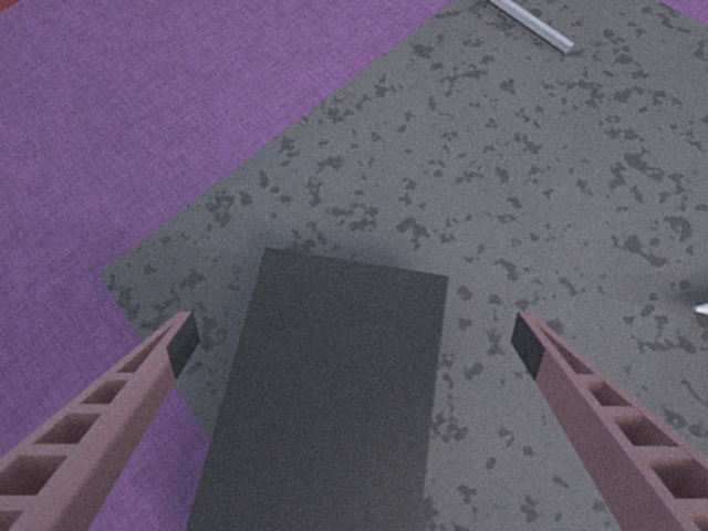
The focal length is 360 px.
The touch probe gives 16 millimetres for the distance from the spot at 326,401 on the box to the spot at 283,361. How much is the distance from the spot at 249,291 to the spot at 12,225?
112 millimetres
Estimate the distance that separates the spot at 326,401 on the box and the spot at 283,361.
16 millimetres
